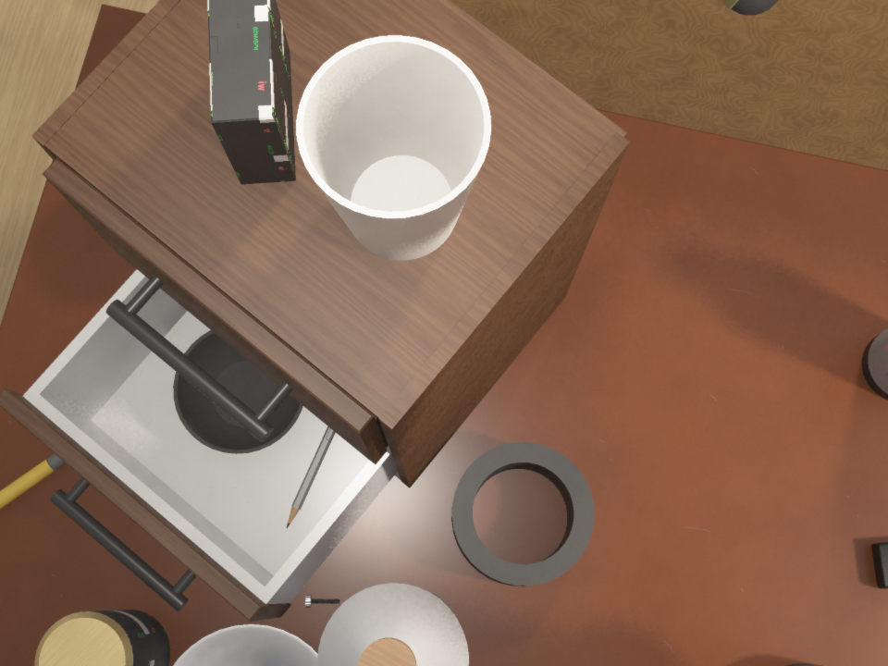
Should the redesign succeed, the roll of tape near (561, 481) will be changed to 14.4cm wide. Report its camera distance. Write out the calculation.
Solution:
Actual span ≈ 10.7 cm
Edges: (451, 514), (594, 514)
Span in pixels = 594 − 451 = 143 px
Focal length ≈ 1190 px
Distance = focal length × actual span ÷ span in pixels = 1190 × 10.7 ÷ 143 = 89.0 cm
